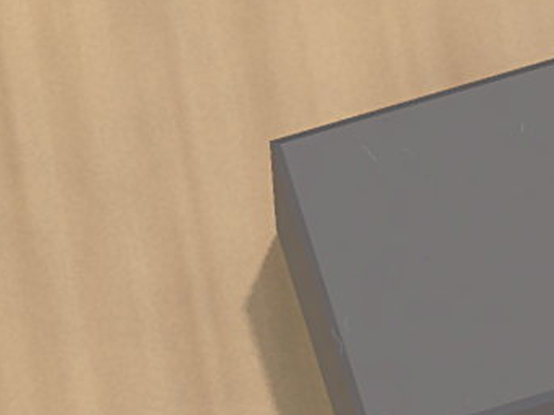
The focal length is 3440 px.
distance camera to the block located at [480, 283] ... 45cm
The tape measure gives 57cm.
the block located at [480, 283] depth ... 57cm
